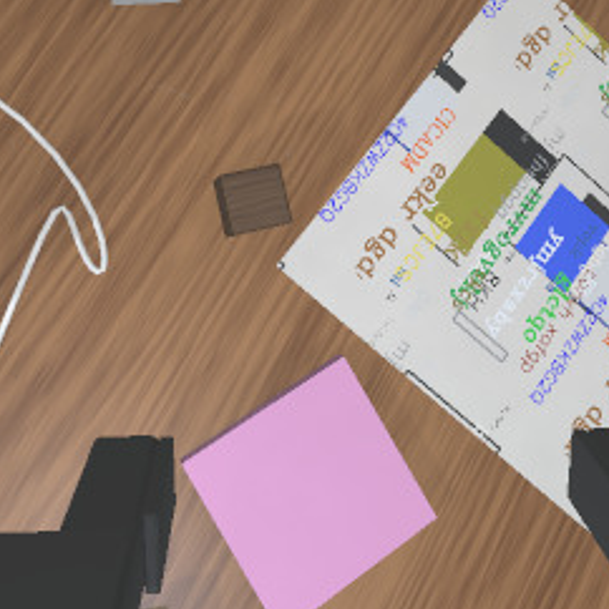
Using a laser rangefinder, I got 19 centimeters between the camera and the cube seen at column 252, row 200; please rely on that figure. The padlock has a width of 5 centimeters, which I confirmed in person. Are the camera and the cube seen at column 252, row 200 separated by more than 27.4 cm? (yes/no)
No.
